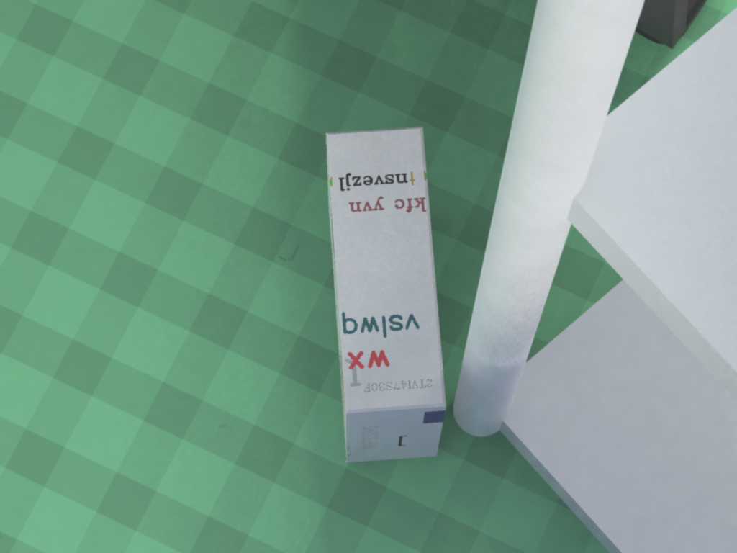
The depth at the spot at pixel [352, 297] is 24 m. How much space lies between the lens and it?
Roughly 24.4 in. The 24 m figure must have the wrong number or unit.
